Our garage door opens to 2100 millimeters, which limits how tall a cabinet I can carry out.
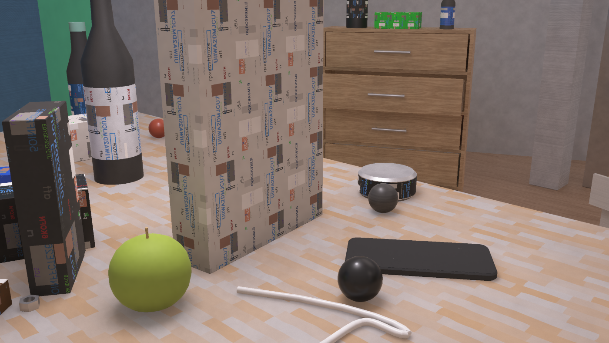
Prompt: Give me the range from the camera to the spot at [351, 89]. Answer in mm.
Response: 2274 millimeters

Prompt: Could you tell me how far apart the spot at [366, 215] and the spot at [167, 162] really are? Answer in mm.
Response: 285 millimeters

